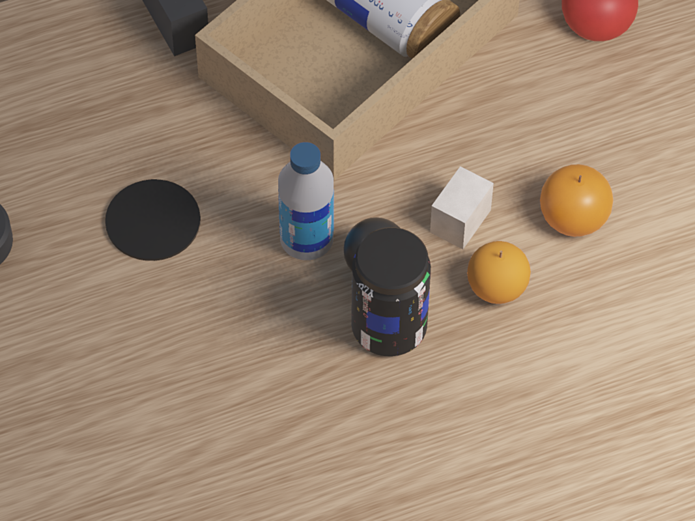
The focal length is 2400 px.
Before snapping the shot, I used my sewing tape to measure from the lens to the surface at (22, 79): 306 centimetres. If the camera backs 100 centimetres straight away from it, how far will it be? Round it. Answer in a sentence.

It works out to 406 centimetres.

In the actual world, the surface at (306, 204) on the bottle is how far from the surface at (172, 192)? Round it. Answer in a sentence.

It comes to 23 centimetres.

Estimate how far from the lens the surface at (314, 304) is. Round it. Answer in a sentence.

The camera is 288 centimetres from the surface at (314, 304).

